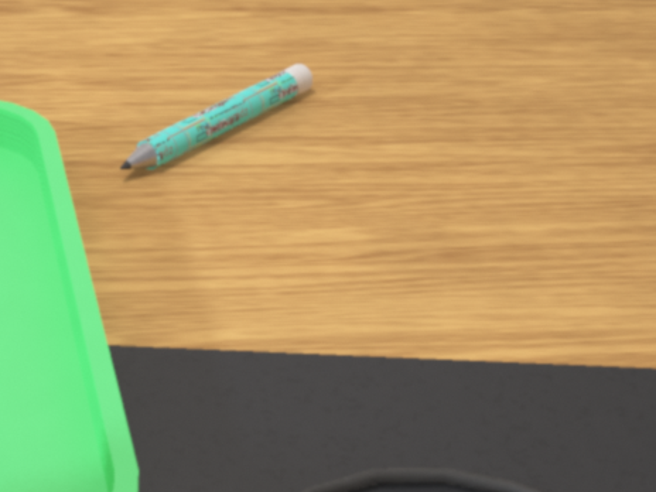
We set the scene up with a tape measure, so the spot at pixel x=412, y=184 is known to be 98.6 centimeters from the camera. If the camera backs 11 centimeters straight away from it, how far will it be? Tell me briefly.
That comes to 109.6 centimeters.
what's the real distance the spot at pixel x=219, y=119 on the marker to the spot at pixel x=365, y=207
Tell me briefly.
It comes to 10.4 centimeters.
